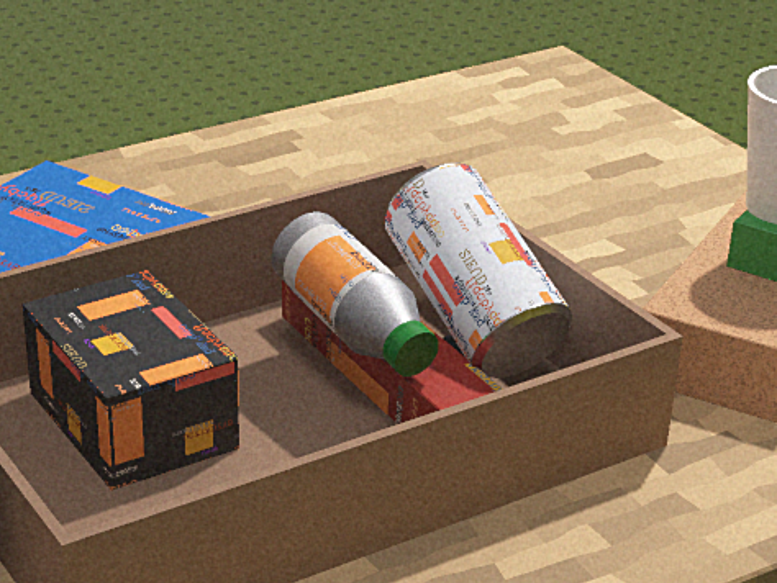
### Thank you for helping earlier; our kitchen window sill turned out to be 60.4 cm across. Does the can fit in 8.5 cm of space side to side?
Yes.

